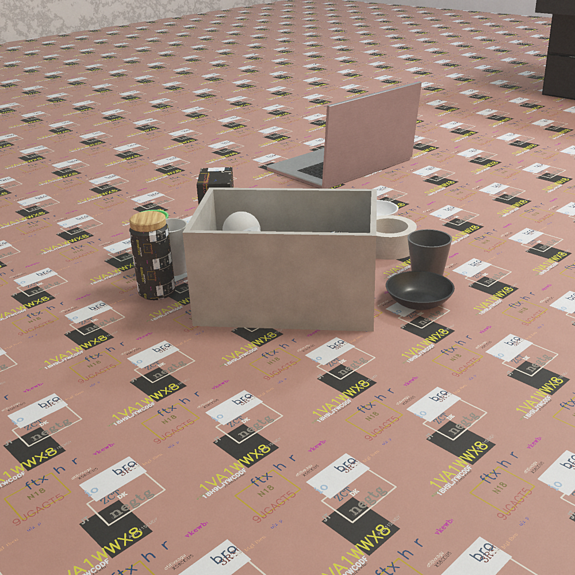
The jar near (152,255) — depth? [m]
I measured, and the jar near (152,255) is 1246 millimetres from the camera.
1.246 m
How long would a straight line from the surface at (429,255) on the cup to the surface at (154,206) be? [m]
0.713 m
